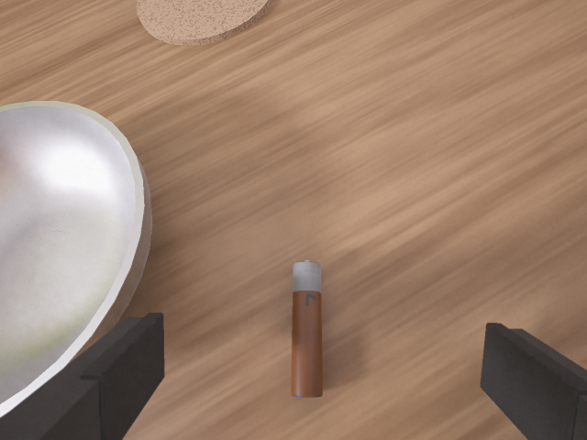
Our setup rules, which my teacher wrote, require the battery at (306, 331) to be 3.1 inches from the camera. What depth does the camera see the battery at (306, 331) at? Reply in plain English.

The camera depth at the battery at (306, 331) is 4.3 inches.

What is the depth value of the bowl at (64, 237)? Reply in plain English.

The distance between the lens and the bowl at (64, 237) is 5.6 inches.

